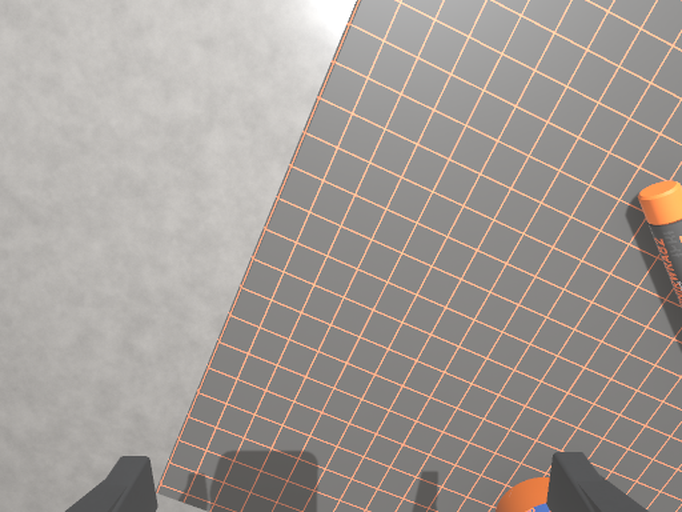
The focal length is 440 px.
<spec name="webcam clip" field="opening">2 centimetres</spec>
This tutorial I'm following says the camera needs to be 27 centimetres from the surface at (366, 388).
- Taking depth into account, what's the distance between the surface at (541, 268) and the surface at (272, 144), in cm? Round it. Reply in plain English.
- The distance from the surface at (541, 268) to the surface at (272, 144) is 89 centimetres.
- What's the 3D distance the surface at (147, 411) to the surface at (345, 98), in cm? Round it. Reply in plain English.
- The 3D distance between the surface at (147, 411) and the surface at (345, 98) comes to 125 centimetres.
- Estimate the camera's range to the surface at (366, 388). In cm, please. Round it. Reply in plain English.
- In camera coordinates, the surface at (366, 388) has a depth of 20 centimetres.
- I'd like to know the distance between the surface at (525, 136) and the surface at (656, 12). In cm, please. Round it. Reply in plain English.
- Going straight from the surface at (525, 136) to the surface at (656, 12) covers 6 centimetres.
